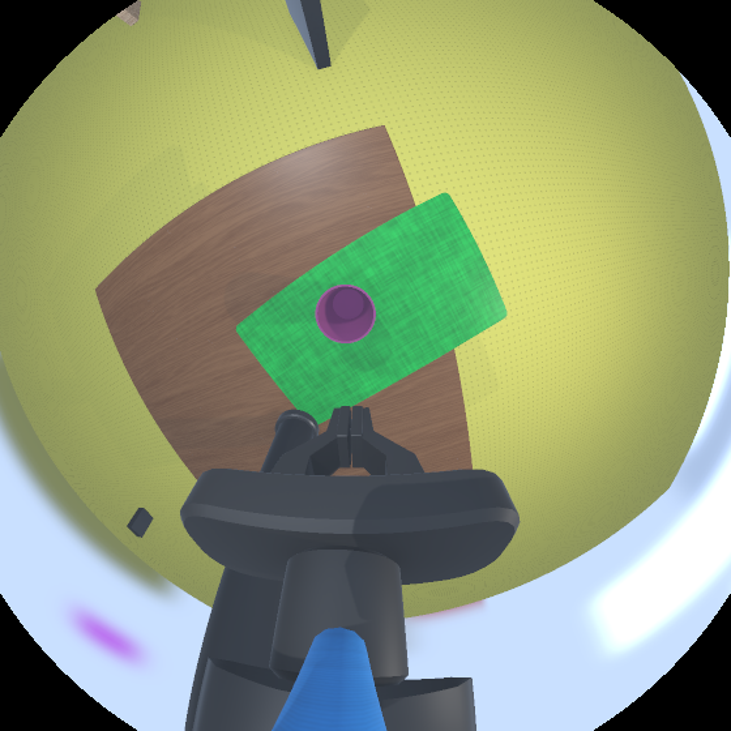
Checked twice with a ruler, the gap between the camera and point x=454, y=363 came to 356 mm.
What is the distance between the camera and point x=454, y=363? 356 mm
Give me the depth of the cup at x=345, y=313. About 324 mm
